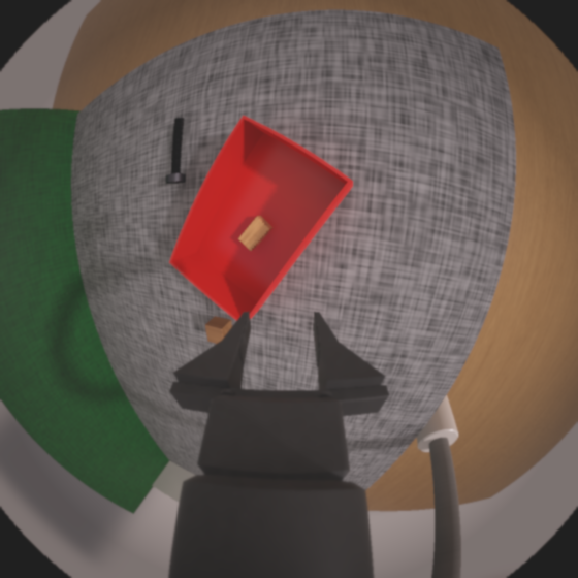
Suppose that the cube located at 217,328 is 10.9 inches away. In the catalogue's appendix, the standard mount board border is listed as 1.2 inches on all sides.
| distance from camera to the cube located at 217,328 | 10.9 inches |
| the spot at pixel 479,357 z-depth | 37.1 inches |
